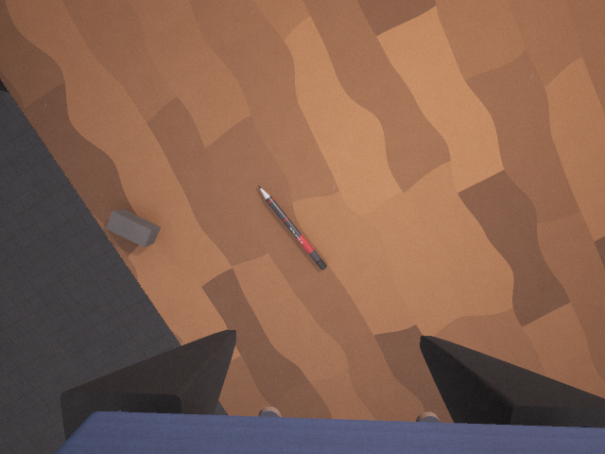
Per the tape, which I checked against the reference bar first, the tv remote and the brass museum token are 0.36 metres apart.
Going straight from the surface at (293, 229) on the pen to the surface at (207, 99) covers 0.182 metres.
